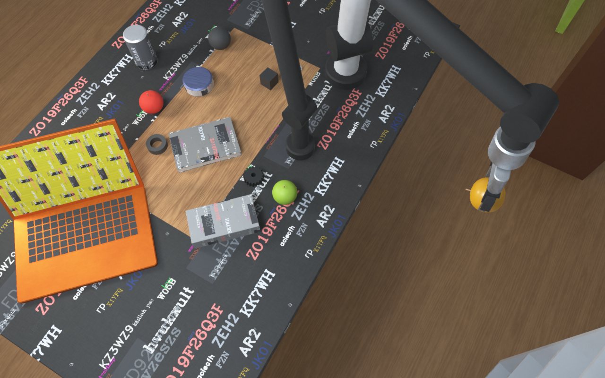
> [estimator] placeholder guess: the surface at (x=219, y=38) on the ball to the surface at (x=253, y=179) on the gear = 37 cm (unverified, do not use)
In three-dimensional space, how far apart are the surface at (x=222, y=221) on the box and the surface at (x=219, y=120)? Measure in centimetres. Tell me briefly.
roughly 30.9 cm
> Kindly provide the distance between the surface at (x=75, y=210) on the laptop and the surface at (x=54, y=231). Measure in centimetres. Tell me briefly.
Approximately 7 cm.
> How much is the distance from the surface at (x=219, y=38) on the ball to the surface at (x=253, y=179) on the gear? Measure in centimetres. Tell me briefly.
I get 45.6 cm.
